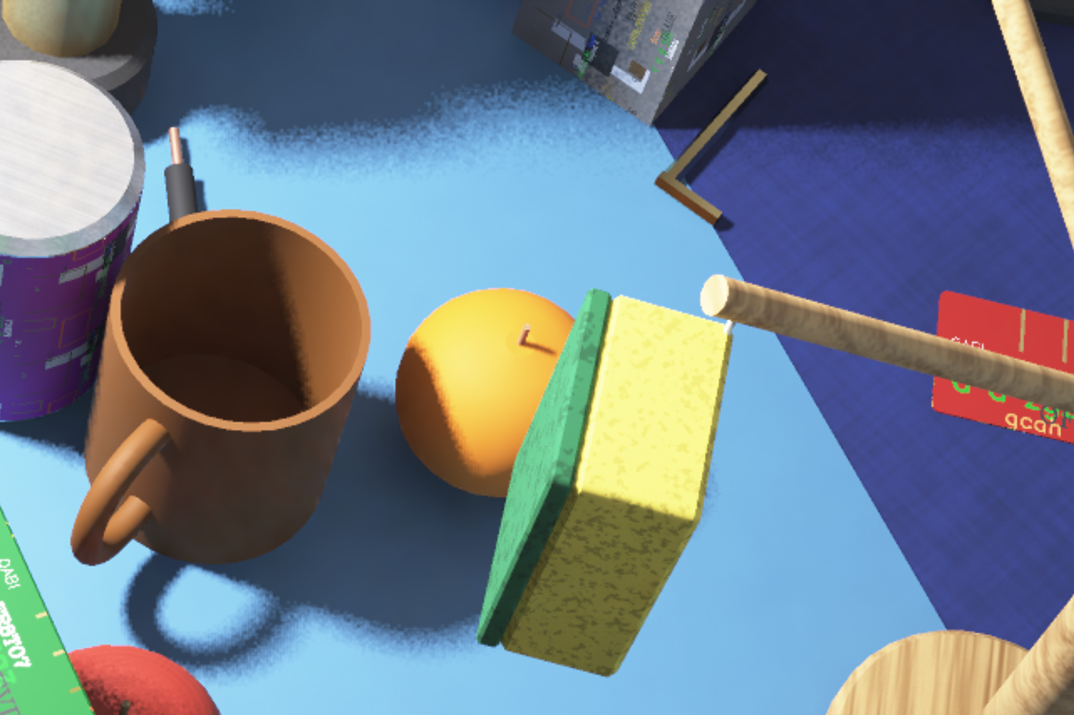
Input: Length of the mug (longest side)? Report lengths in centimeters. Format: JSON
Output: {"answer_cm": 11.9}
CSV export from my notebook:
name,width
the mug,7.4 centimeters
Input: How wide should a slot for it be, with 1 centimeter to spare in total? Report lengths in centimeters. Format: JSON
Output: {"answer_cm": 8.4}
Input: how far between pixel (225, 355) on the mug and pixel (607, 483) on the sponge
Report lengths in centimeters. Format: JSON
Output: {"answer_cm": 34.7}
